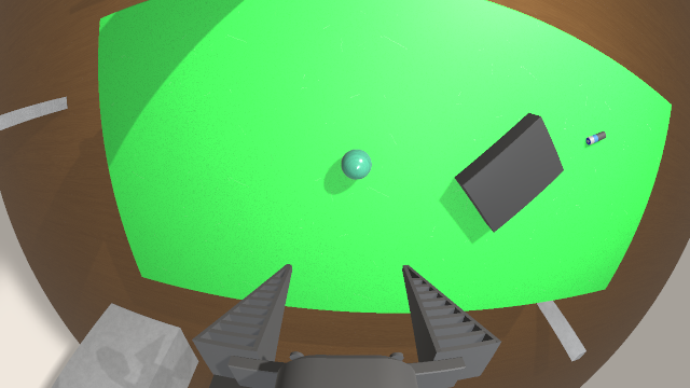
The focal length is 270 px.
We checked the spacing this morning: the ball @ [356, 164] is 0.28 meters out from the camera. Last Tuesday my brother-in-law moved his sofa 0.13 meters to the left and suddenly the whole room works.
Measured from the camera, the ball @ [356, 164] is 0.28 meters away.
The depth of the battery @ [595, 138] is 0.273 meters.
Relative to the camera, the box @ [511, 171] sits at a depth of 0.283 meters.
